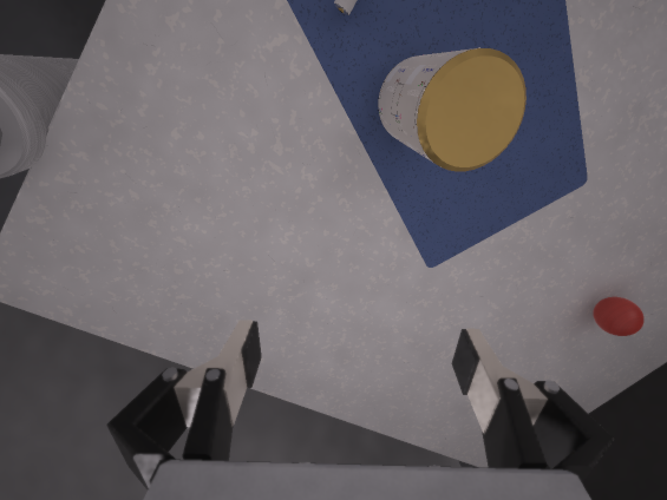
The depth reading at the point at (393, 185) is 32.3 centimeters.
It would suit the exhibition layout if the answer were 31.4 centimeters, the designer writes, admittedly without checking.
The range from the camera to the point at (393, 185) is 32.3 centimeters.
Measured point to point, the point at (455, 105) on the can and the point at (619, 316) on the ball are 44.1 centimeters apart.
